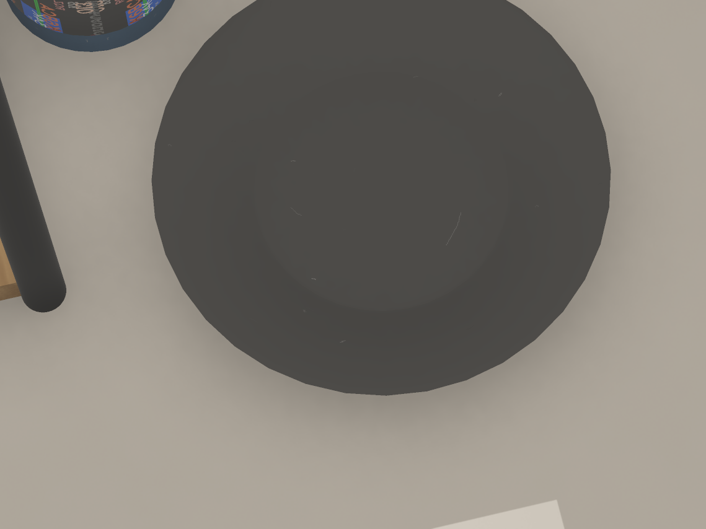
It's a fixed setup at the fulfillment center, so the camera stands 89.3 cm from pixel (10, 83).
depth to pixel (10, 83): 89.3 cm
